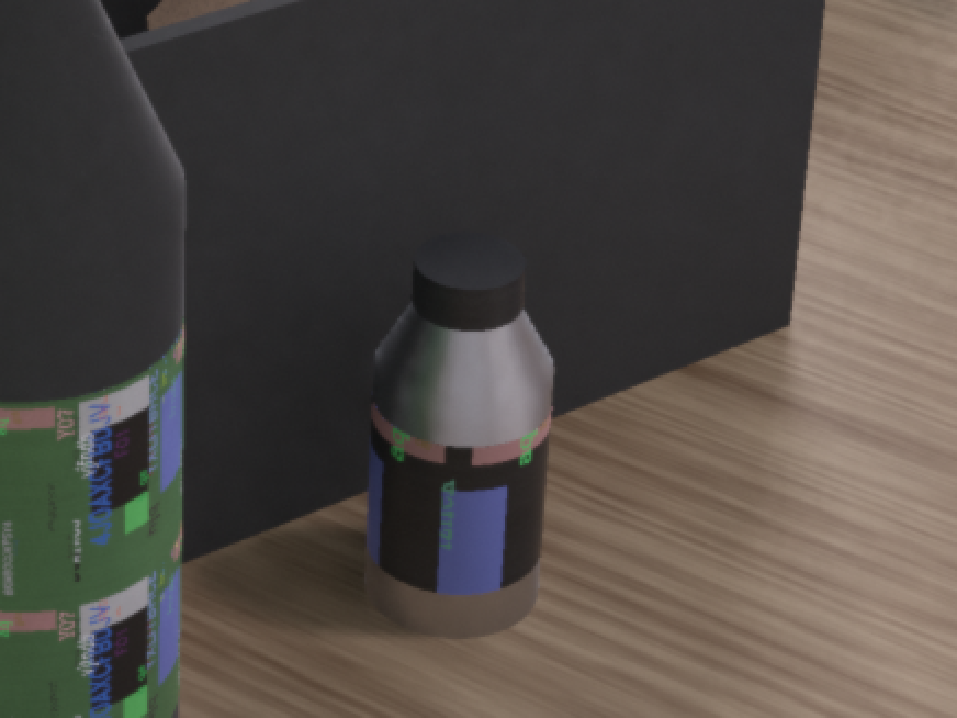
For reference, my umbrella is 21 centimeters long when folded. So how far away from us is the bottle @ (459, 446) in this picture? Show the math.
Real size ≈ 11.4 cm
Edge pixels: (451, 638), (469, 234)
Apparent size = sqrt((469 - 451)^2 + (638 - 234)^2) = 404 px
Focal length ≈ 3440 px
Distance from the camera = focal length * real size / apparent size = 3440 * 11.4 / 404 = 97.1 cm
